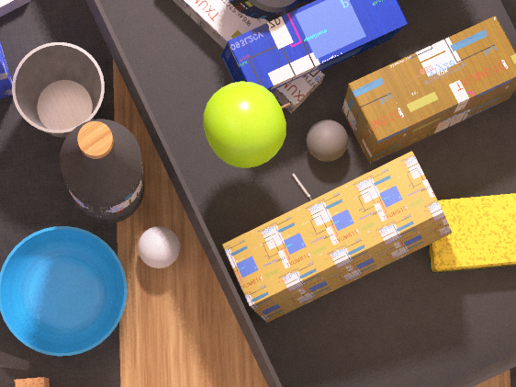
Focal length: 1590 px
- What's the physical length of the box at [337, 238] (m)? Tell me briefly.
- The overall length of the box at [337, 238] works out to 0.21 m.
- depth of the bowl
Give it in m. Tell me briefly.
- Along the camera's viewing axis, the bowl is 1.63 m out.
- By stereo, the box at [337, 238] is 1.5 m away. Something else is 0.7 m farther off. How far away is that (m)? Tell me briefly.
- That comes to 2.2 m.
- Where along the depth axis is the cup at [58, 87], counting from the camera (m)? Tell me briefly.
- The camera sees the cup at [58, 87] at a depth of 1.63 m.
